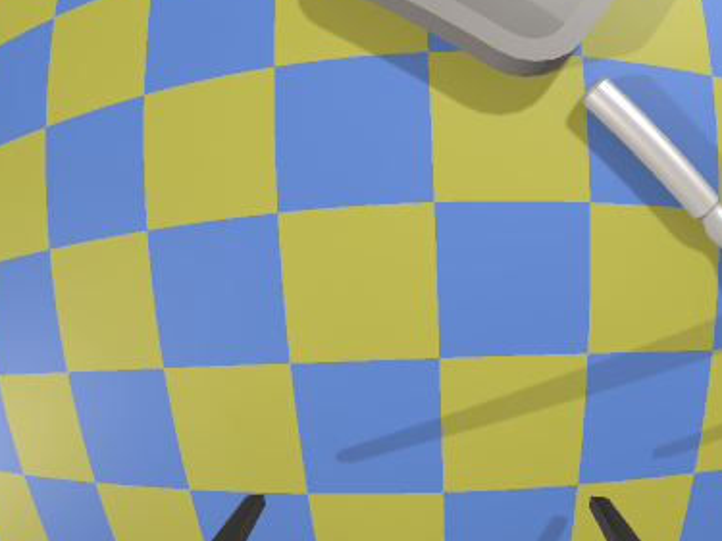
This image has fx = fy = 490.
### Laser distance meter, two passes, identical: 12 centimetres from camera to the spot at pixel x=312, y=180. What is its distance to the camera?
12 centimetres.

